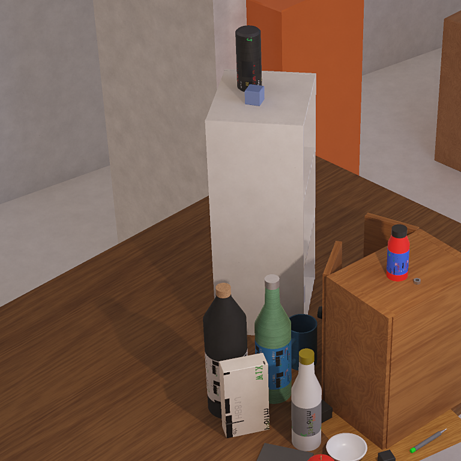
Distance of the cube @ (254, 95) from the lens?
The cube @ (254, 95) sits 2.52m from the camera.

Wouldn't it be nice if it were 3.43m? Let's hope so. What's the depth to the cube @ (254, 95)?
Measured from the camera, the cube @ (254, 95) is 2.52m away.

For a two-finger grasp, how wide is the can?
The span of the can from edge to edge is 0.05m.

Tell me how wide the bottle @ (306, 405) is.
Width-wise, the bottle @ (306, 405) comes in at 0.06m.

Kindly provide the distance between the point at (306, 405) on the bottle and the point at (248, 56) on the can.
Going straight from the point at (306, 405) on the bottle to the point at (248, 56) on the can covers 0.73m.

